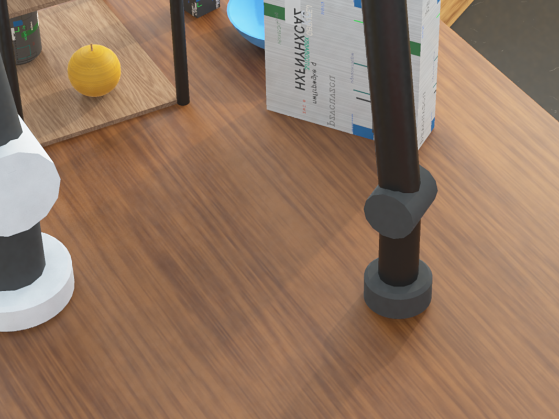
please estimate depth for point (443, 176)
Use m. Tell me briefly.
1.97 m from the camera.
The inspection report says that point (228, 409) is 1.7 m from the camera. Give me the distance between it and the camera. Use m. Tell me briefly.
The camera is 1.7 m from point (228, 409).
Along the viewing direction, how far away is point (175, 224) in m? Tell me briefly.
The depth is 1.92 m.
